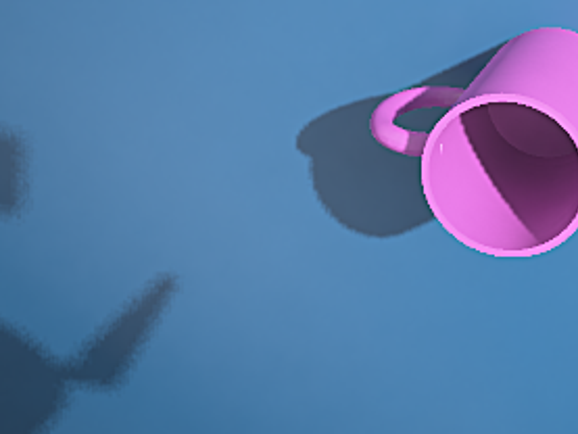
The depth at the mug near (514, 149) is 15.6 inches.
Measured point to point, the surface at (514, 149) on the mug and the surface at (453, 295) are 4.1 inches apart.
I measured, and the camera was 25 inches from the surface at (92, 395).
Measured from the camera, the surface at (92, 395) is 25 inches away.
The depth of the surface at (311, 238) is 18.9 inches.
